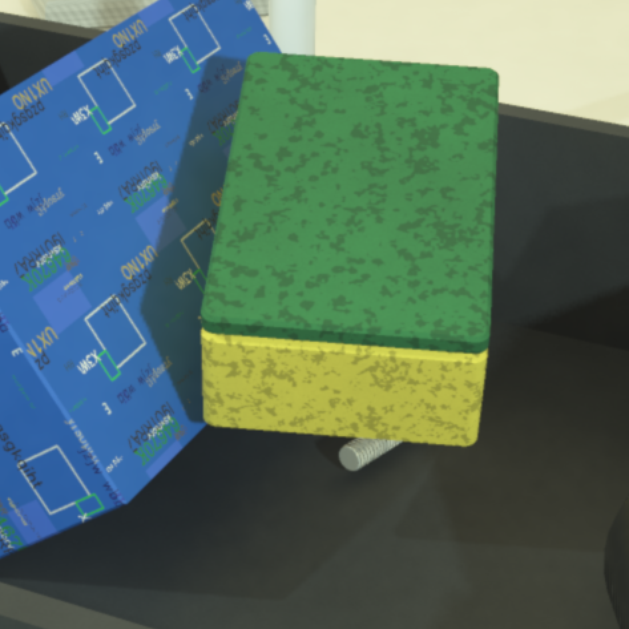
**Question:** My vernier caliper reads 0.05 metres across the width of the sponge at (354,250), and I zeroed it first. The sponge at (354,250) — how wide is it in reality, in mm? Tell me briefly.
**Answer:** The width of the sponge at (354,250) is 50 millimetres.

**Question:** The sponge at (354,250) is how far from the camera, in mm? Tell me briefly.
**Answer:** The z-distance from the camera to the sponge at (354,250) is 352 millimetres.

